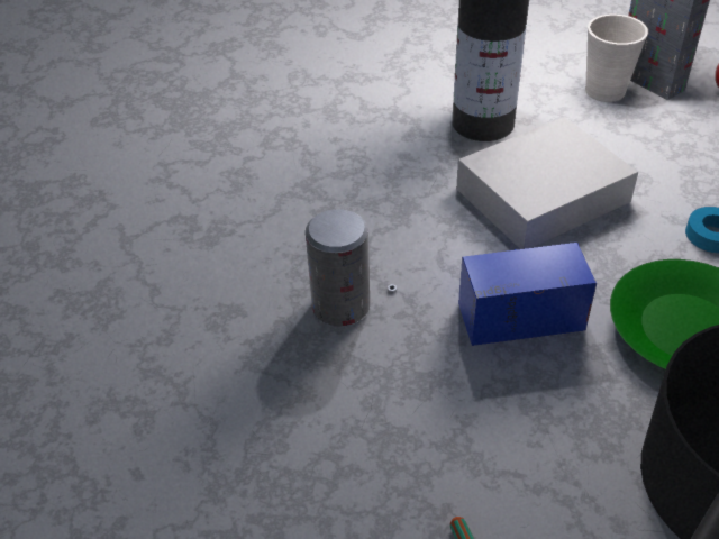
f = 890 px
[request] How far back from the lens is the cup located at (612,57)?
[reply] About 1223 mm from the camera.
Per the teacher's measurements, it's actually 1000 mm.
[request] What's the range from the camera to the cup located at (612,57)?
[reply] That's 1000 mm.
